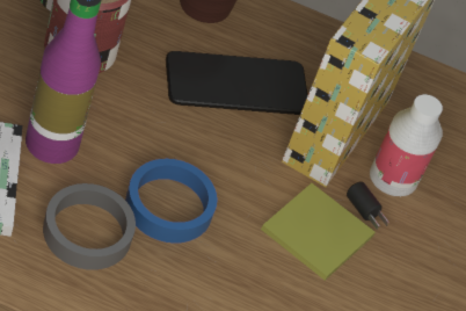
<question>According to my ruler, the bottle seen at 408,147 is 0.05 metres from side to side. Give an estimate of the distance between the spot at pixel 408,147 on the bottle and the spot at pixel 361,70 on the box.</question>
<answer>The segment joining the spot at pixel 408,147 on the bottle and the spot at pixel 361,70 on the box has a length of 0.12 metres.</answer>
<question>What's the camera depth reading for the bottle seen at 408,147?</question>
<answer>The bottle seen at 408,147 is at a depth of 1.74 metres.</answer>
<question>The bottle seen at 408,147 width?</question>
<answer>Edge to edge, the bottle seen at 408,147 spans 0.05 metres.</answer>
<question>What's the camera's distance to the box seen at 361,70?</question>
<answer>The box seen at 361,70 has a depth from the camera of 1.67 metres.</answer>
